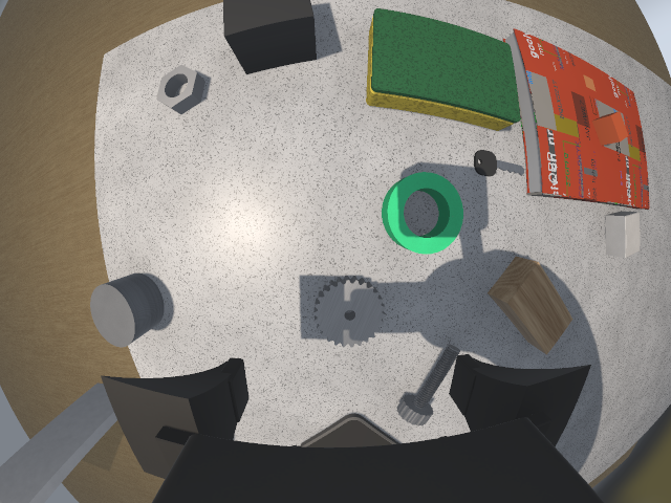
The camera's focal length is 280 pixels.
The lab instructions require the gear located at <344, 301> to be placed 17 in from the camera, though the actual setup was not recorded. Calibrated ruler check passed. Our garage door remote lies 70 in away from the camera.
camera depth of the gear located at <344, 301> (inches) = 7
